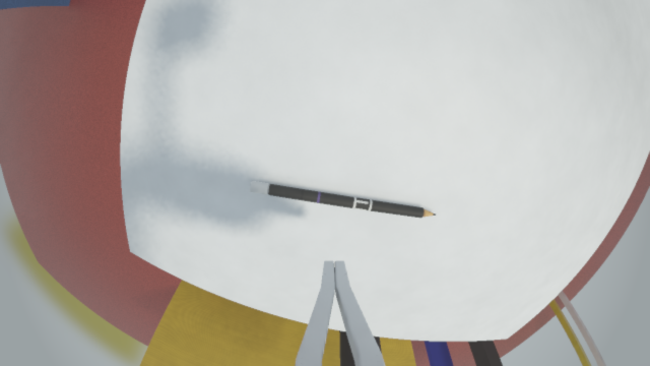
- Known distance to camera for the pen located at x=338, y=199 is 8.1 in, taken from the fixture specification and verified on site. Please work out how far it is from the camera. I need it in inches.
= 8.1
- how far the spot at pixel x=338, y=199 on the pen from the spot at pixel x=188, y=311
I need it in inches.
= 26.1
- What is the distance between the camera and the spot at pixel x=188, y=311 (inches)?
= 22.1
